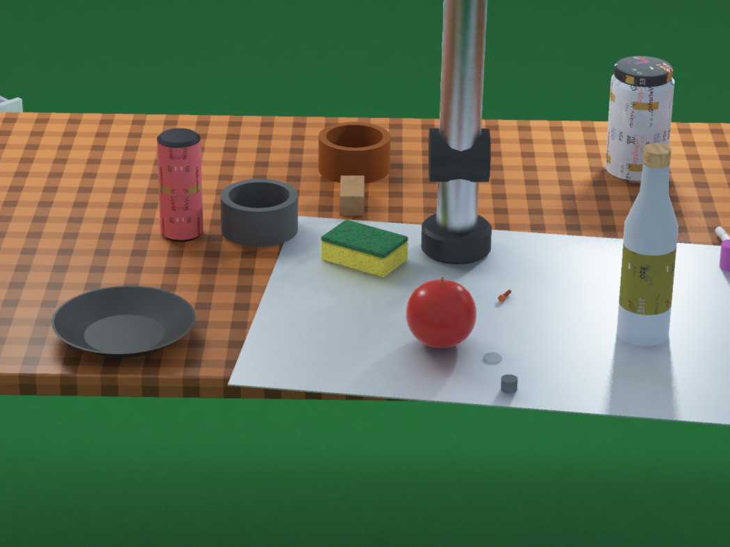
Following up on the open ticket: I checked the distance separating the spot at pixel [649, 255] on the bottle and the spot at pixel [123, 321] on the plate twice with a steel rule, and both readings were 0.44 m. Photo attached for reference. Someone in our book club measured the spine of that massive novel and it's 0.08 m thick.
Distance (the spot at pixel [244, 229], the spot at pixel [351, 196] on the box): 0.12 m
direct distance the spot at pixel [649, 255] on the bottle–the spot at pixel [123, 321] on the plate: 0.44 m
